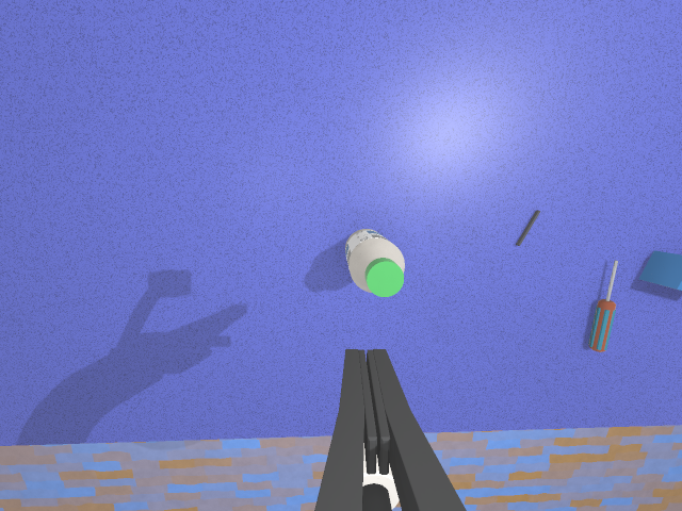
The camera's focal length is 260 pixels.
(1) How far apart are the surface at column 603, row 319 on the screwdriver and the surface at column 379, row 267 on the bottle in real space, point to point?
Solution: 357 mm.
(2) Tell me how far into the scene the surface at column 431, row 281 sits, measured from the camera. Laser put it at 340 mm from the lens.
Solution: 340 mm.
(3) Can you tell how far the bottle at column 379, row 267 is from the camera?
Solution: 204 mm.
